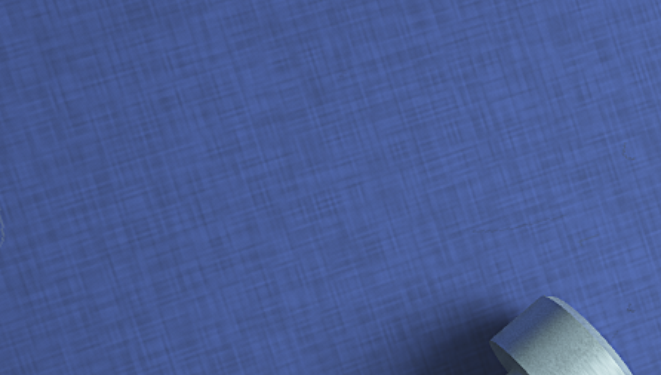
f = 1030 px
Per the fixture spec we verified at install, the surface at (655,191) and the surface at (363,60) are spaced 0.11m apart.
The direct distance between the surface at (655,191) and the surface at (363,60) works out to 0.11m.
